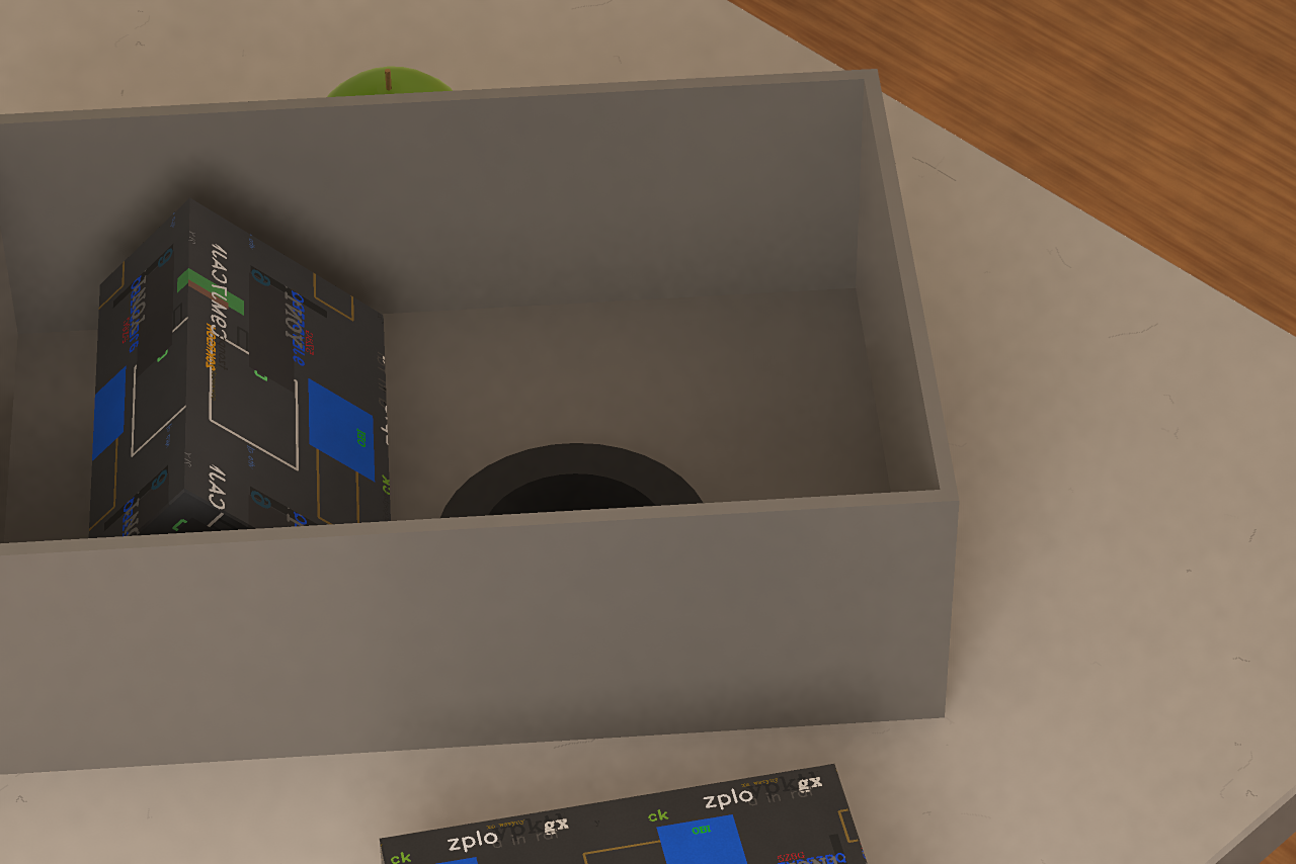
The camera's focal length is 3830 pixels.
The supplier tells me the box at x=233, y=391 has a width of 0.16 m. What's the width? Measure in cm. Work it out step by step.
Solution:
Actual size ~ 16.0 cm, as given
Answer: 16.0 cm
